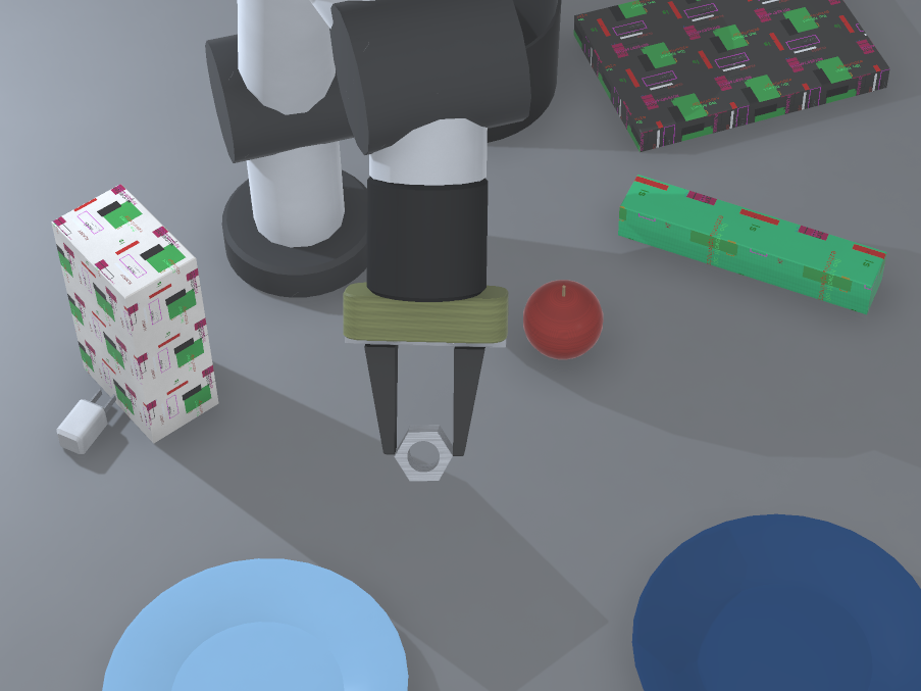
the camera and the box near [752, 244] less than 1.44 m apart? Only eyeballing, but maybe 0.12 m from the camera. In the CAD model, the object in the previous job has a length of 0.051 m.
no

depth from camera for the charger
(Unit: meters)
1.65 m

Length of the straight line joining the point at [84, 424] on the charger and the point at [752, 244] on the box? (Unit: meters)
0.54 m

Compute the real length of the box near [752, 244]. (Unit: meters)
0.22 m

